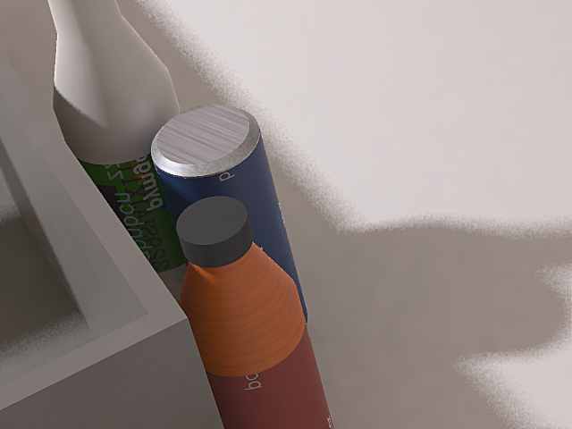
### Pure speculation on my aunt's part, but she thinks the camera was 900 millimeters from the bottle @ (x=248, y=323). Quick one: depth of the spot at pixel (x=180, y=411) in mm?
633

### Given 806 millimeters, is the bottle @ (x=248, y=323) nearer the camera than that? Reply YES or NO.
YES

